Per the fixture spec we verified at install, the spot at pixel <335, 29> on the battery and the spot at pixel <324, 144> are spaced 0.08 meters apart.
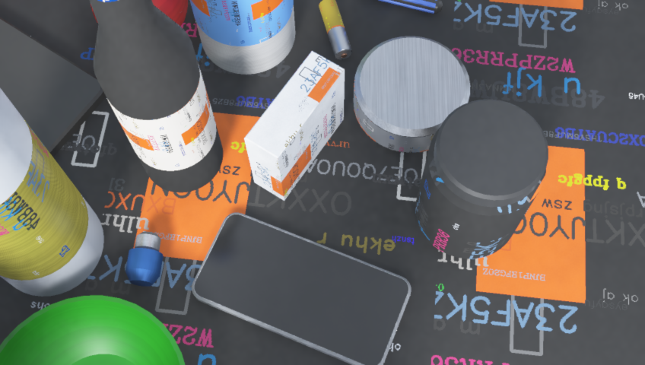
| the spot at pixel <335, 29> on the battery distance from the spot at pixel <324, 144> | 0.08 meters |
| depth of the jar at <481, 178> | 0.4 meters |
